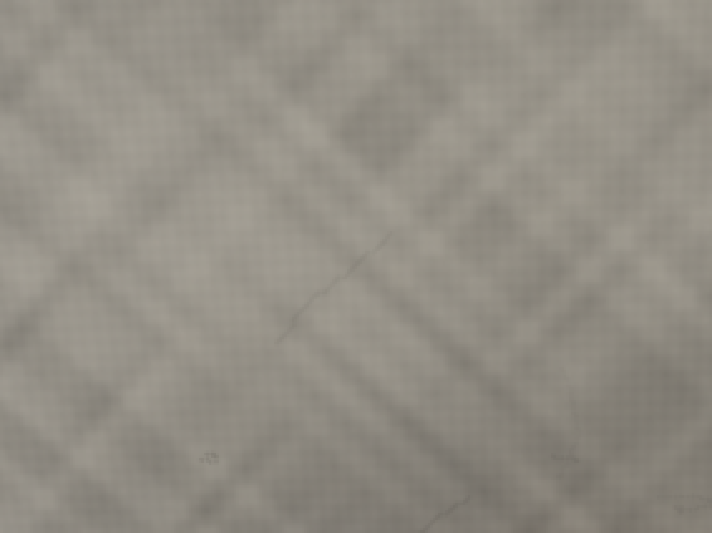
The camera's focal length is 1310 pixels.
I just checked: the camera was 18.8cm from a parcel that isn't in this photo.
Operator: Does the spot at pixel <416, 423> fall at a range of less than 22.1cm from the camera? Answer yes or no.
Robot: Yes.
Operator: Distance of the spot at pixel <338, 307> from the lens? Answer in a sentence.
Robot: It's 13.8cm away.
